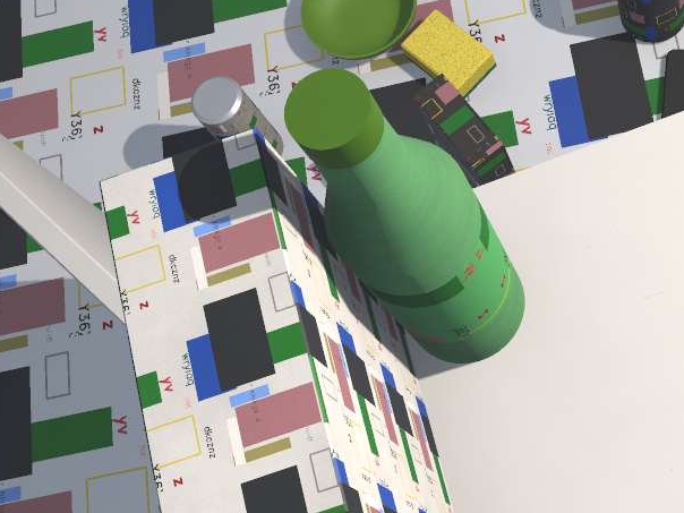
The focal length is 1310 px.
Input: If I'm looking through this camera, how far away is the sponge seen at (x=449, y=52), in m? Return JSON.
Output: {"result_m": 1.4}
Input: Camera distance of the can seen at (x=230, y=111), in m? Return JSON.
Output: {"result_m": 1.29}
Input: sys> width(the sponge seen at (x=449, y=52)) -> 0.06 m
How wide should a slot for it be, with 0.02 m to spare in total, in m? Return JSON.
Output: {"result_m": 0.08}
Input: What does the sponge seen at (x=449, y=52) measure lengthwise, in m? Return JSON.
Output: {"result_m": 0.09}
